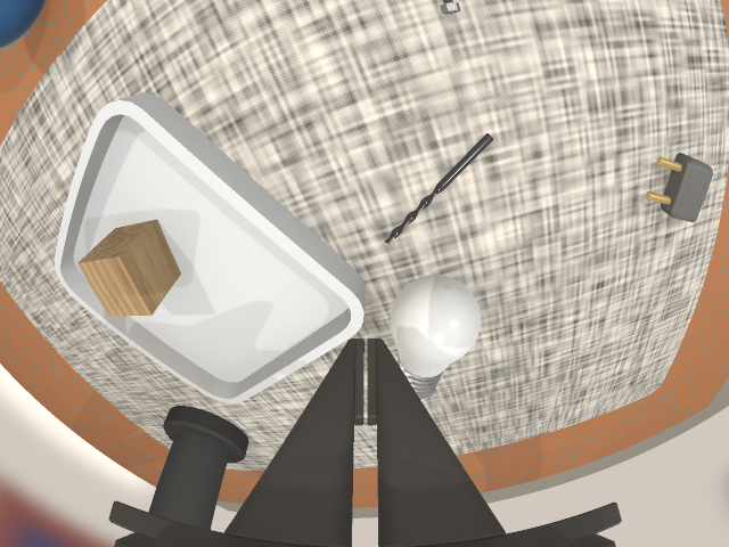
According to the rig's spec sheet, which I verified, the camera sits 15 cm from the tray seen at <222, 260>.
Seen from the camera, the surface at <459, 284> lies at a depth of 13 cm.
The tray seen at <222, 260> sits 15 cm from the camera.
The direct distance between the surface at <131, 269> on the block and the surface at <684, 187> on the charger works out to 25 cm.
